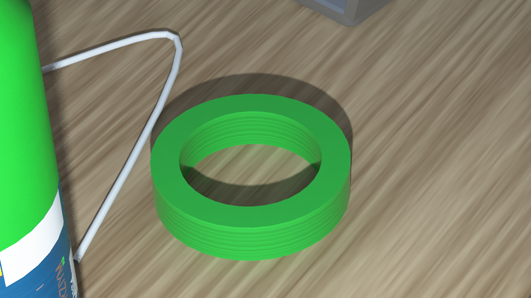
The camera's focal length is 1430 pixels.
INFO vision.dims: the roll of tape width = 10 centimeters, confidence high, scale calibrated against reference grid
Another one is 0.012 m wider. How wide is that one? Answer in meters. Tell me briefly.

It works out to 0.112 m.

